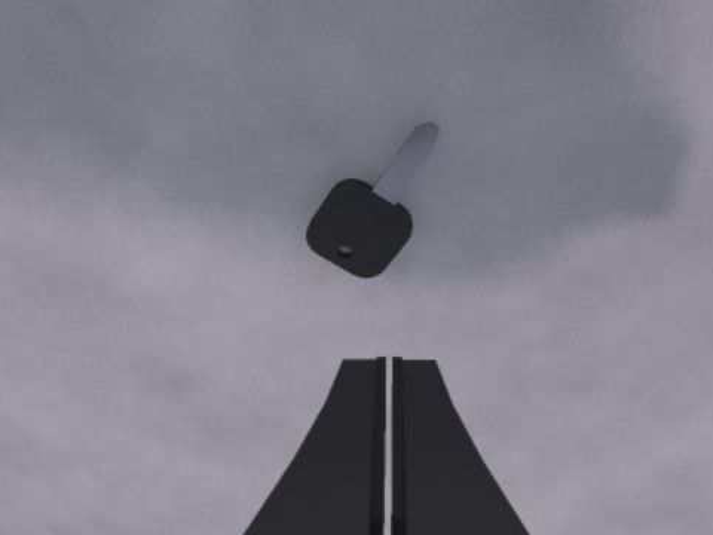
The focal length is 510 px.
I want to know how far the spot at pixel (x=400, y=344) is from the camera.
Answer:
6.4 inches.
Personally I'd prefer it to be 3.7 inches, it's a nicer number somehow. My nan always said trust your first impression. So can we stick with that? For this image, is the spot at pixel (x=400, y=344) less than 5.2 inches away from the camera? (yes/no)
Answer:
No.
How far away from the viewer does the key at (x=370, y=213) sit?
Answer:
5.3 inches.
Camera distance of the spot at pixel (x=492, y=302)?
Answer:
6 inches.
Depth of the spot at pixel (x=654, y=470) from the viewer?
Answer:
7.3 inches.
